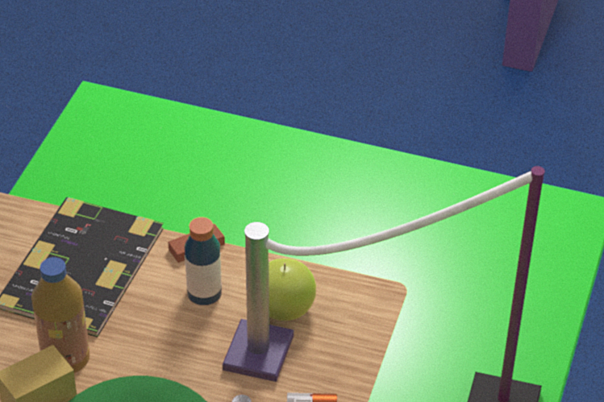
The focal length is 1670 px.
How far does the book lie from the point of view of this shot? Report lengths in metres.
2.21 m
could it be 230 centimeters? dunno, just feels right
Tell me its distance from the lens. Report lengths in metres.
2.21 m
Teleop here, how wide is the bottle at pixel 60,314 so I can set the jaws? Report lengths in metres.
0.06 m
